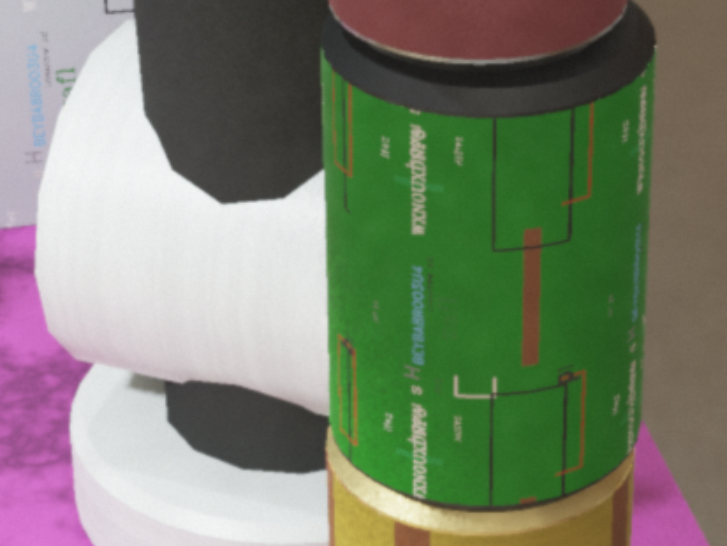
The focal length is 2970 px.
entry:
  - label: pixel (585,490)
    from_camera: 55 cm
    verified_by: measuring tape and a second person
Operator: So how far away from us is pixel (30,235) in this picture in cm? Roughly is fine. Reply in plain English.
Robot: 85 cm.
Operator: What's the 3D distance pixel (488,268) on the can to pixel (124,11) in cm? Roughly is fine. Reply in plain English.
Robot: 34 cm
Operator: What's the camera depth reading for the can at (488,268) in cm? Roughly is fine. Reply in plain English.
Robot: 51 cm.
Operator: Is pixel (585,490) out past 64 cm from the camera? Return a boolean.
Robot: False
